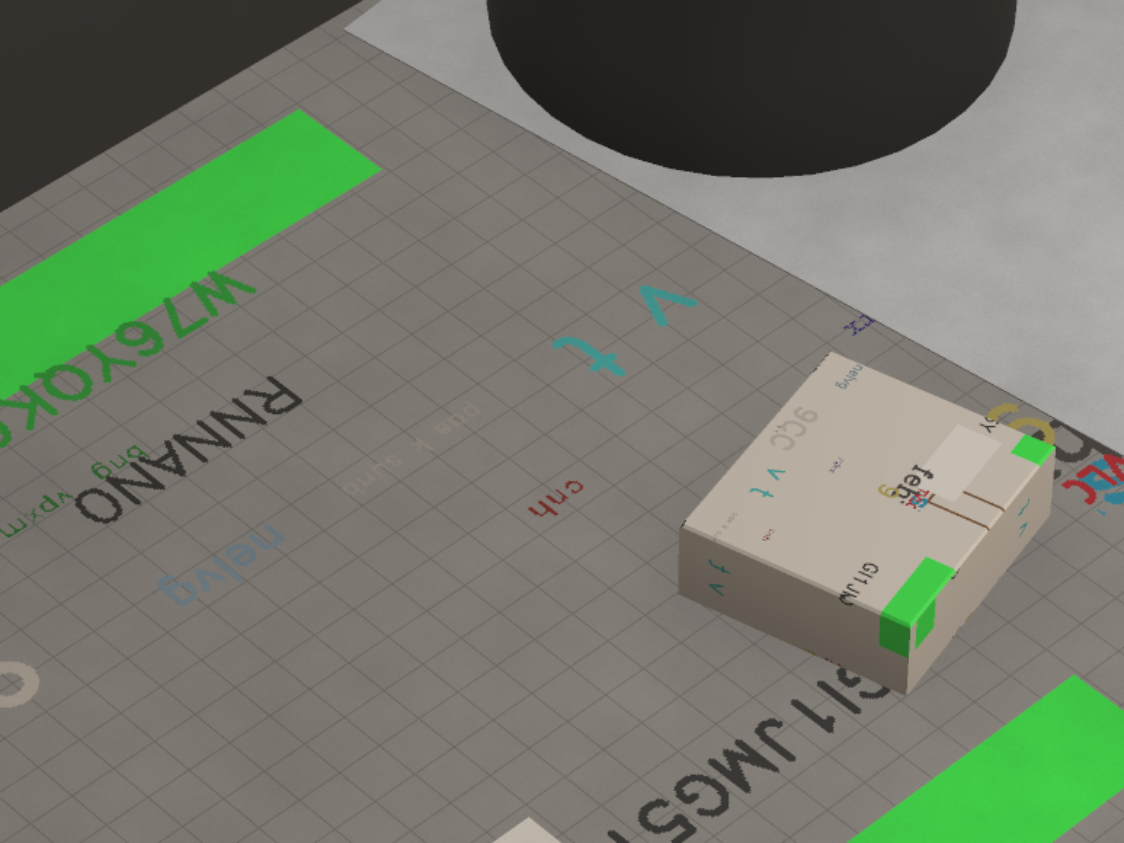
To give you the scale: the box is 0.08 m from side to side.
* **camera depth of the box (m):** 1.45
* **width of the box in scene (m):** 0.08
